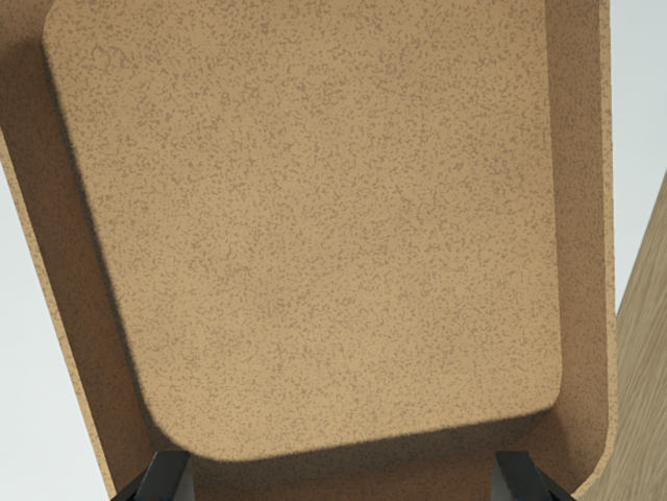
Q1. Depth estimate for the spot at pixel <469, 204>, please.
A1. roughly 32.4 cm

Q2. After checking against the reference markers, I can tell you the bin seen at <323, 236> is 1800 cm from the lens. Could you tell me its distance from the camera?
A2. Roughly 32.6 cm. The 1800 cm figure must have the wrong number or unit.

